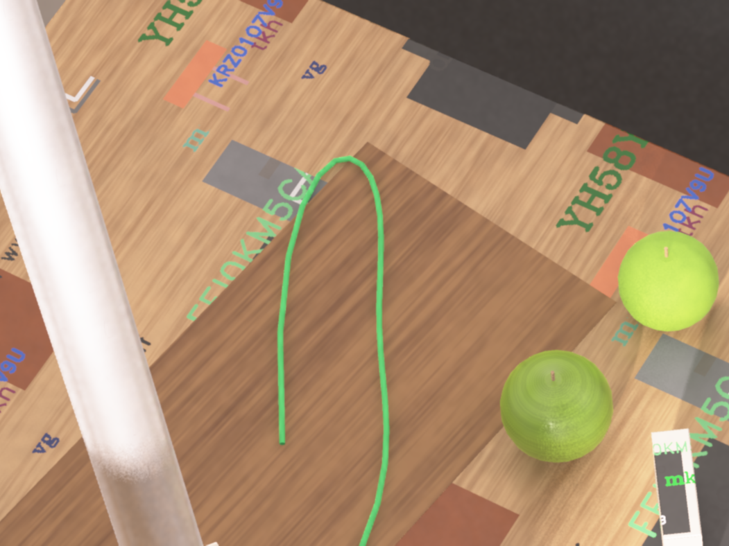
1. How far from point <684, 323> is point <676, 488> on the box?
0.16 m or so.
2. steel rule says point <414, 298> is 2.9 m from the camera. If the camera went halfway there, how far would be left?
It works out to 1.45 m.
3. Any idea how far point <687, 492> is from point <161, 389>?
I get 0.42 m.
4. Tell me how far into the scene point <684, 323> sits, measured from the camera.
2.83 m from the camera.
